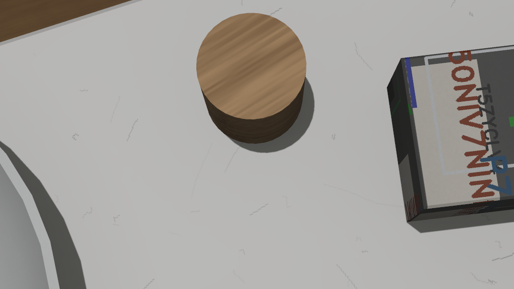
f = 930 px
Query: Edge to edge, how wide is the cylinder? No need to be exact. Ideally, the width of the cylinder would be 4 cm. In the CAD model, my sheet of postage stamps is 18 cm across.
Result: 3 cm.
